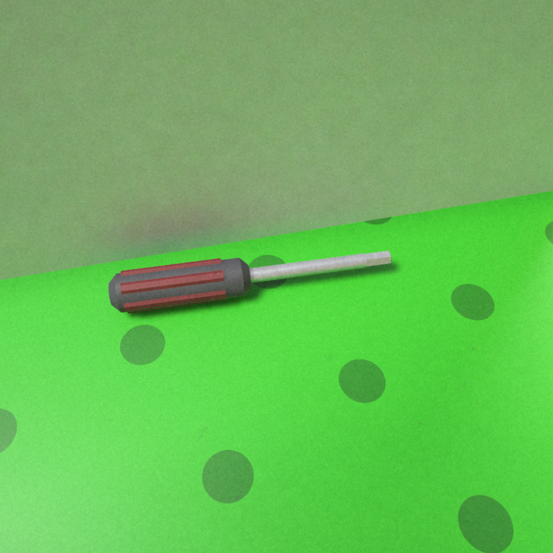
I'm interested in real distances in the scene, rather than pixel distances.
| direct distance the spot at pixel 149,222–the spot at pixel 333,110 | 7.8cm |
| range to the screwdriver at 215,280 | 19.3cm |
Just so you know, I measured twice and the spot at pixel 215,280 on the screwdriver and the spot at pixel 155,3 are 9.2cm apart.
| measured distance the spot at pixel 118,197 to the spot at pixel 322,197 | 7.7cm |
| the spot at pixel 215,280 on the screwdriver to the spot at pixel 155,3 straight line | 9.2cm |
